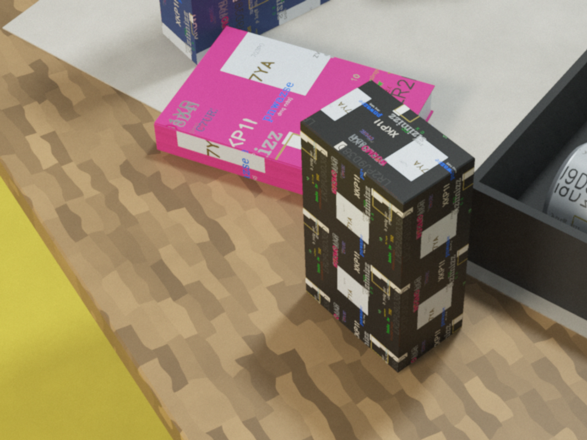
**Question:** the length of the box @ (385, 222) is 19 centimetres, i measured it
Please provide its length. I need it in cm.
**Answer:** 19 centimetres

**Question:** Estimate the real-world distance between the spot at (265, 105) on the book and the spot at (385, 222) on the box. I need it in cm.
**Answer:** 26.1 centimetres

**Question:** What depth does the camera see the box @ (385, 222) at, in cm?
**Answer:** 95.2 centimetres

